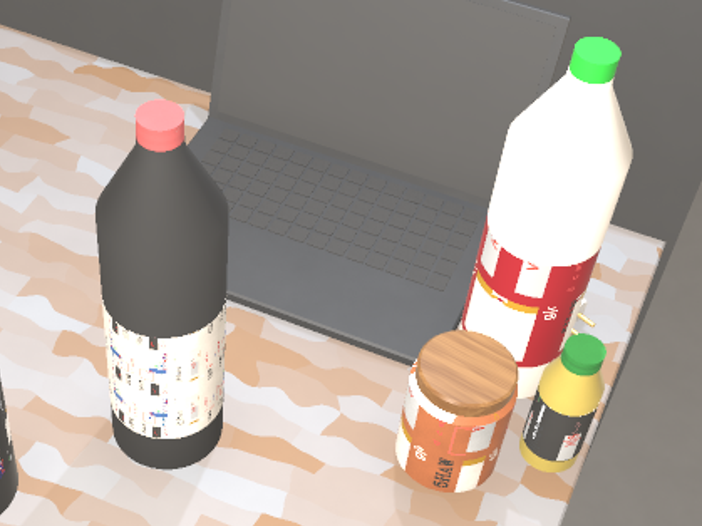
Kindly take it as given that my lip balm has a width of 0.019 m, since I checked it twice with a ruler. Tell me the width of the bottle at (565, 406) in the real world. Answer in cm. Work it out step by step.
Distance from the camera ≈ 94.1 cm
Edge pixels: (537, 391), (593, 413)
Apparent size = sqrt((593 - 537)^2 + (413 - 391)^2) = 60 px
Focal length ≈ 1260 px
Real size = distance from the camera * apparent size / focal length = 94.1 * 60 / 1260 = 4.5 cm
